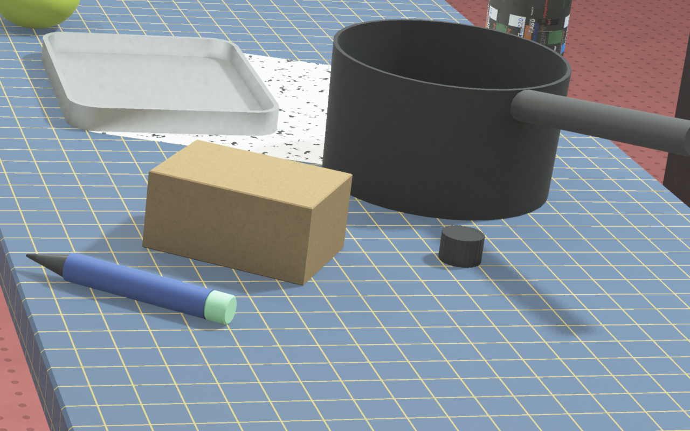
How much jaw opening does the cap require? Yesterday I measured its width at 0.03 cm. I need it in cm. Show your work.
0.03 cm can't be right, so I'll go by the picture.
Depth ~ 136.2 cm
Opposite edges: (440, 243), (482, 249)
Apparent span = sqrt((482 - 440)**2 + (249 - 243)**2) = 42 px
Focal length ~ 2100 px
Actual span = depth * apparent span / focal length = 136.2 * 42 / 2100 = 2.7 cm
